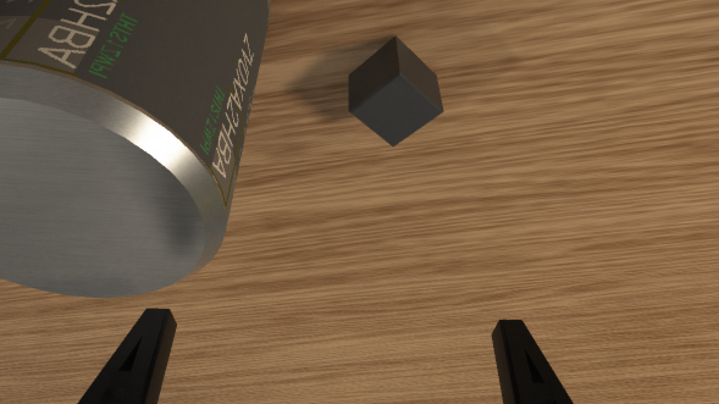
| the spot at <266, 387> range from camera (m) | 0.454 |
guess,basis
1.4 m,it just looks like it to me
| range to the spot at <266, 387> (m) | 0.454 |
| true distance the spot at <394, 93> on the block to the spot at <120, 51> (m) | 0.109 |
